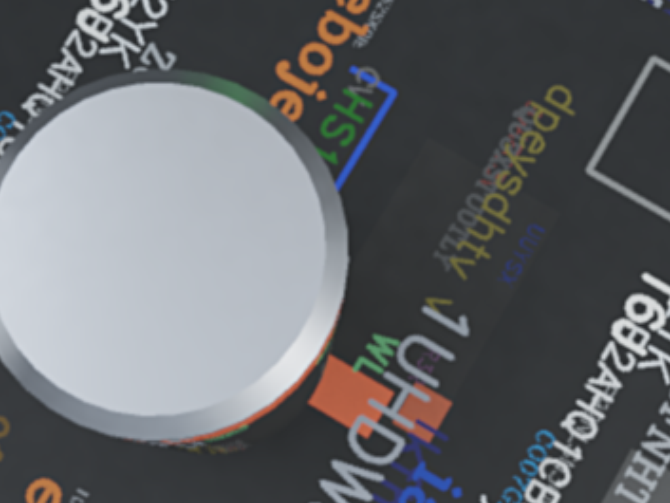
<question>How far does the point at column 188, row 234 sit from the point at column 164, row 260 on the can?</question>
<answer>0.006 m</answer>
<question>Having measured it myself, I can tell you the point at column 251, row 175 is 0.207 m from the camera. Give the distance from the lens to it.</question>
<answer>0.207 m</answer>
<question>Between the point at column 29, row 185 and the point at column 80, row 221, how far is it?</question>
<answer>0.011 m</answer>
